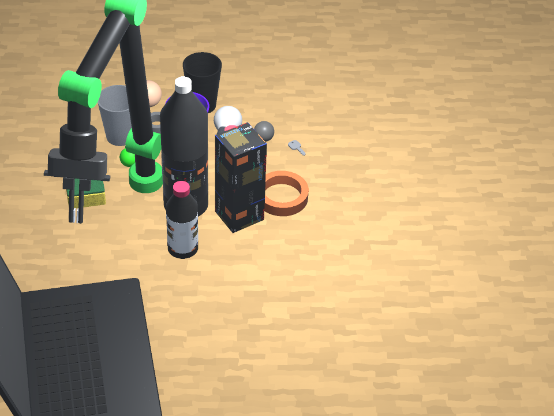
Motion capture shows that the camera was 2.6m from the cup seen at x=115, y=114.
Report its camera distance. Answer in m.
2.6m
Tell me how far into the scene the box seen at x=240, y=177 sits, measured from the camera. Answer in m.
2.42m
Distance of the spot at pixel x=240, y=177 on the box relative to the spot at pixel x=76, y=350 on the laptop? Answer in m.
0.44m
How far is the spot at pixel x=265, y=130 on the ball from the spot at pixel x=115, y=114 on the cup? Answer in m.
0.31m
